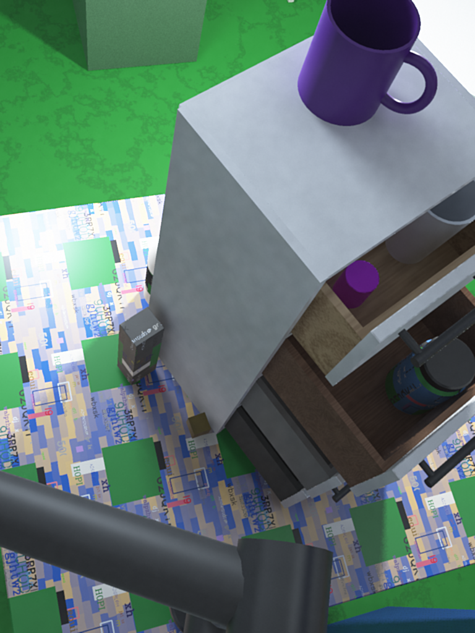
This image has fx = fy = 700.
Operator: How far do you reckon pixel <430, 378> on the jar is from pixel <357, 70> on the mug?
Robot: 33.6 cm.
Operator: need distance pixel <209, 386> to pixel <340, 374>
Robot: 35.2 cm.
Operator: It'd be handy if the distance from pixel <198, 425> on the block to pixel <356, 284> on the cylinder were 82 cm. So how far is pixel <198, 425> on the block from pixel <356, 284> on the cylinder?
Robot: 46.7 cm.
